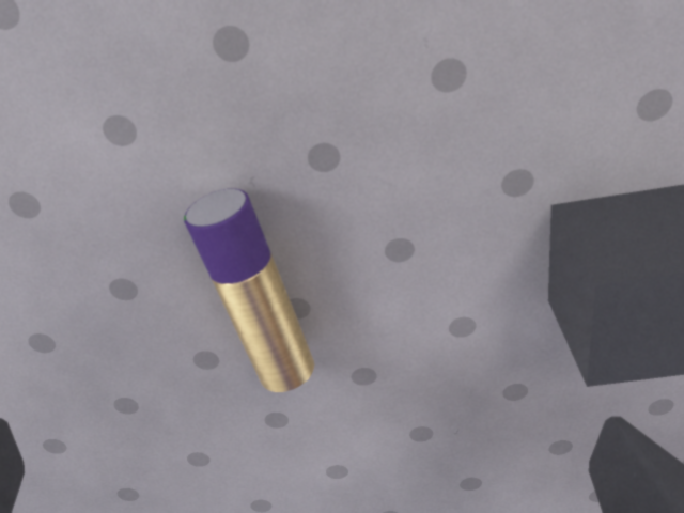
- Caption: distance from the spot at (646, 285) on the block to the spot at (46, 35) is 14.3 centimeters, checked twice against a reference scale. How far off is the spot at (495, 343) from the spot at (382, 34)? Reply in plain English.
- Straight line: 10.2 centimeters.
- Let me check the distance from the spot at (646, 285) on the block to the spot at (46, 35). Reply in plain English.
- I get 14.3 centimeters.
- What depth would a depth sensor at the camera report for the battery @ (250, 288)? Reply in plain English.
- The camera is 16.6 centimeters from the battery @ (250, 288).
